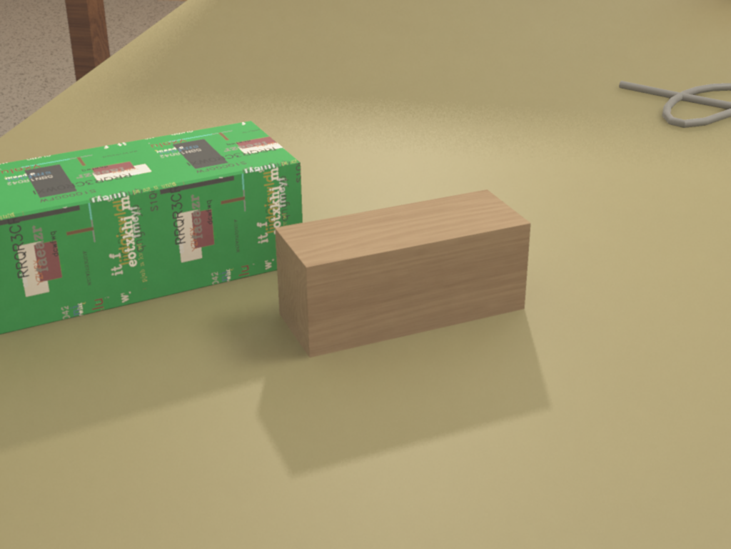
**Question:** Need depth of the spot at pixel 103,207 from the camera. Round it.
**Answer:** 0.35 metres

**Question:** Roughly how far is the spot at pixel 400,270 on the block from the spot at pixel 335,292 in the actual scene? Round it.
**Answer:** 0.02 metres

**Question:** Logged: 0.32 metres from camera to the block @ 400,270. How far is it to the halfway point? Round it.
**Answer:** 0.16 metres

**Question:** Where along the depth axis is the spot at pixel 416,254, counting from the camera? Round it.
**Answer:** 0.32 metres

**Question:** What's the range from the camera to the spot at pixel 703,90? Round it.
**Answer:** 0.53 metres

